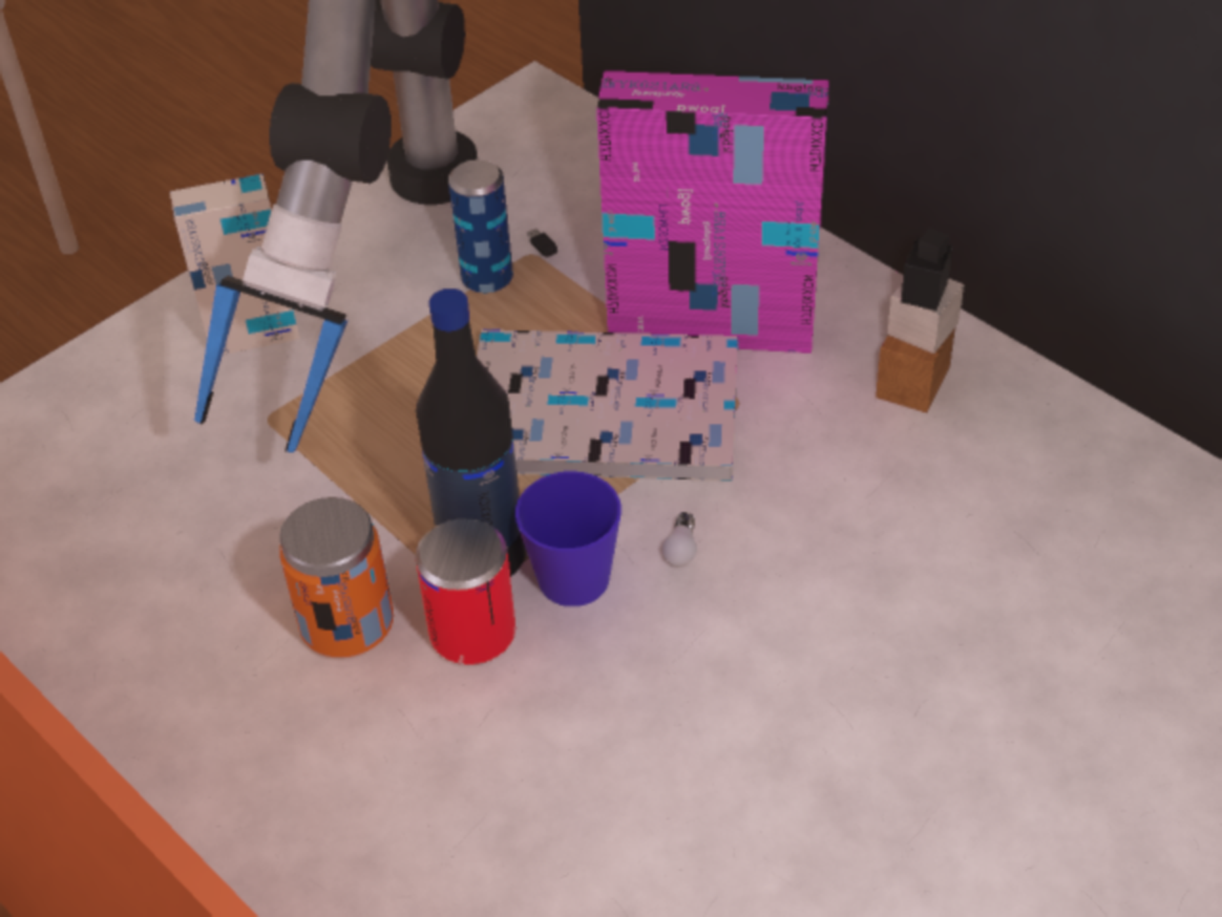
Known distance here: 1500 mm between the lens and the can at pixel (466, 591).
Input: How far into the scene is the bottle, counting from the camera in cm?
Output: 149 centimeters from the camera.
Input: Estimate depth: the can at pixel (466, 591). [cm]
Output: The depth is 150 centimeters.
